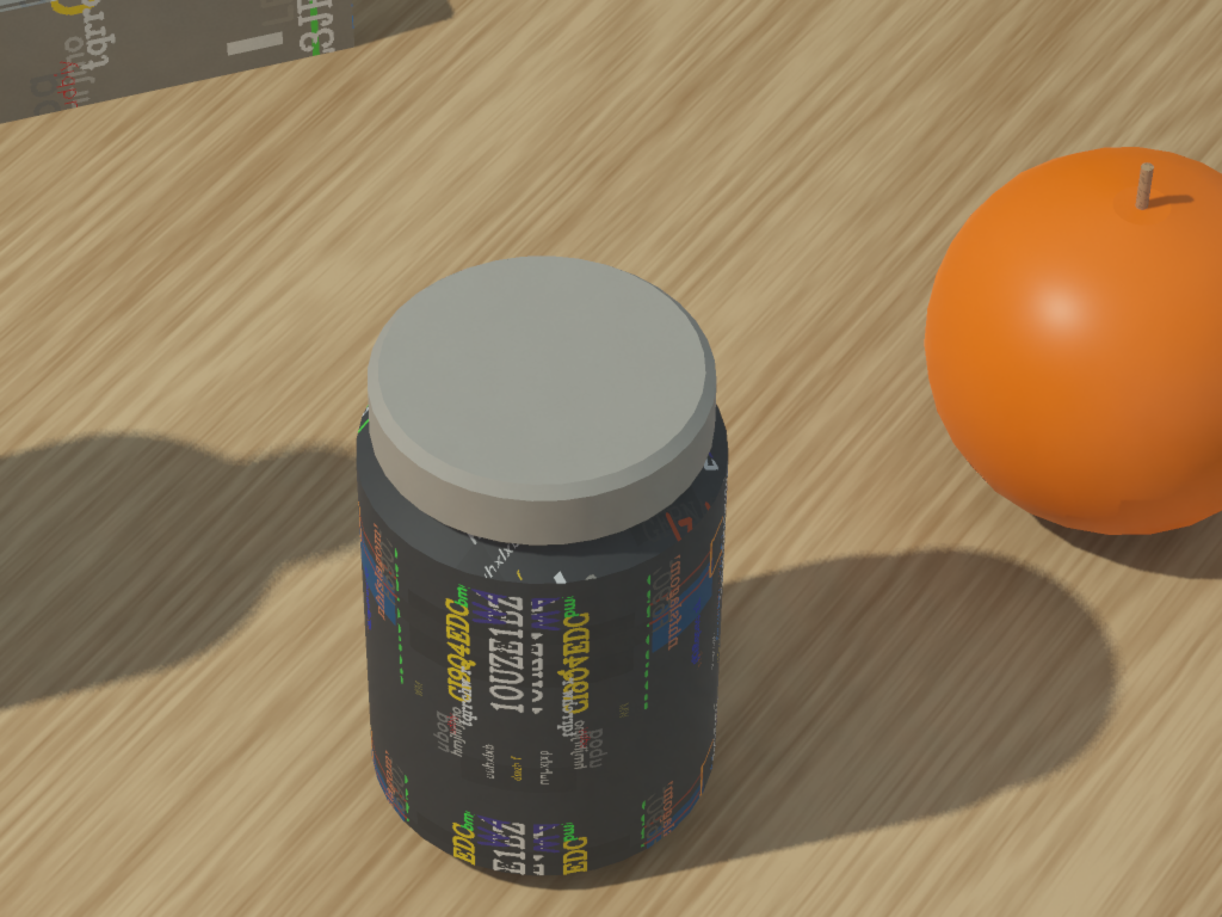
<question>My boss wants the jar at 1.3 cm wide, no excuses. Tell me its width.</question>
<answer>6.5 cm</answer>
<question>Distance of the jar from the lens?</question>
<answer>66.5 cm</answer>
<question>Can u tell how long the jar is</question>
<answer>11.9 cm</answer>
